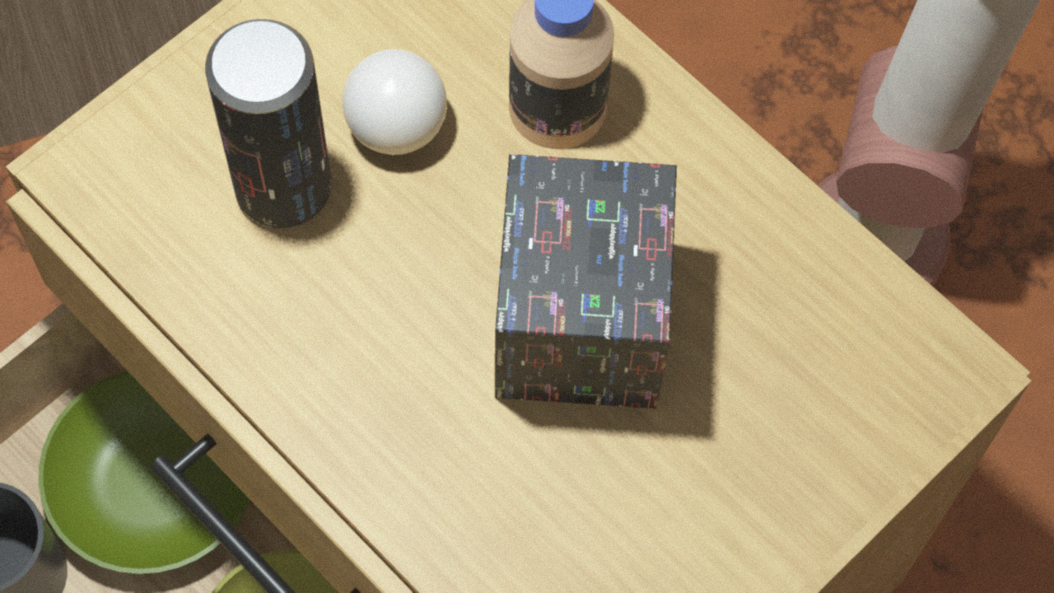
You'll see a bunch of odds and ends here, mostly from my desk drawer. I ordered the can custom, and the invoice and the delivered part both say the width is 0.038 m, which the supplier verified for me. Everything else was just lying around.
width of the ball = 0.041 m
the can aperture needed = 0.038 m
